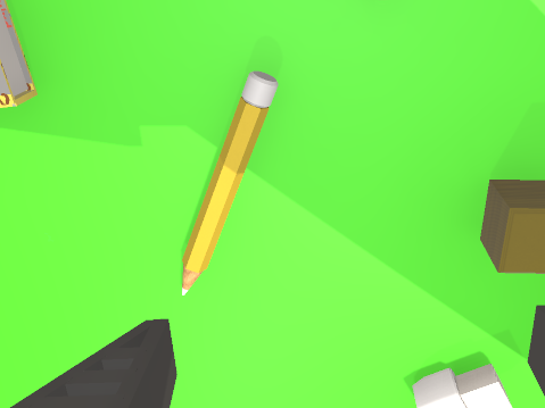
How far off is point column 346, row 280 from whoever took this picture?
Around 208 millimeters.
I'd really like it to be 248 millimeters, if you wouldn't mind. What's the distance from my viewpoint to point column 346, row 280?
Around 208 millimeters.
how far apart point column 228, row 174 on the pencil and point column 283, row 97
Around 33 millimeters.
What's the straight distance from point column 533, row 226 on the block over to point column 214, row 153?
Around 109 millimeters.
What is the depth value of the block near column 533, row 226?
Around 164 millimeters.
